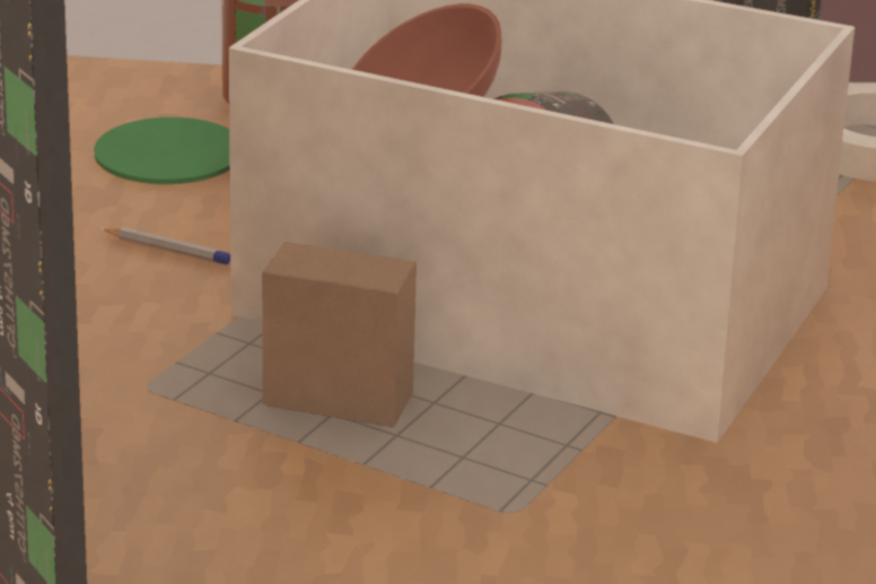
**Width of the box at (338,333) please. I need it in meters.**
~0.08 m

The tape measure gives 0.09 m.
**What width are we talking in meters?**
0.09 m

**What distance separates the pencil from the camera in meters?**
~1.63 m

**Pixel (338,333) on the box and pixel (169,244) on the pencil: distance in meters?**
~0.25 m

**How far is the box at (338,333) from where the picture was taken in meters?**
~1.42 m

